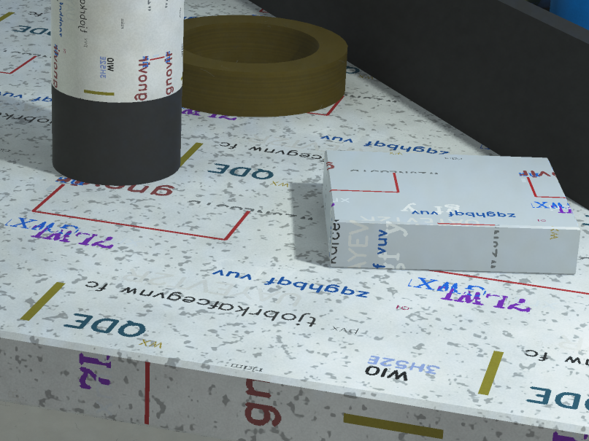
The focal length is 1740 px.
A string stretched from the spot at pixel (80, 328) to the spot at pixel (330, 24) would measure 15.4 inches.
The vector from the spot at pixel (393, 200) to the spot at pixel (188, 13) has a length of 14.5 inches.
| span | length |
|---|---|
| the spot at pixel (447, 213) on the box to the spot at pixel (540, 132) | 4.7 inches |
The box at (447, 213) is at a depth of 28.9 inches.
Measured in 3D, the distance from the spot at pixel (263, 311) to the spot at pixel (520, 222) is 4.7 inches.
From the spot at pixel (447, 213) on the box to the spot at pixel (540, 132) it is 4.7 inches.
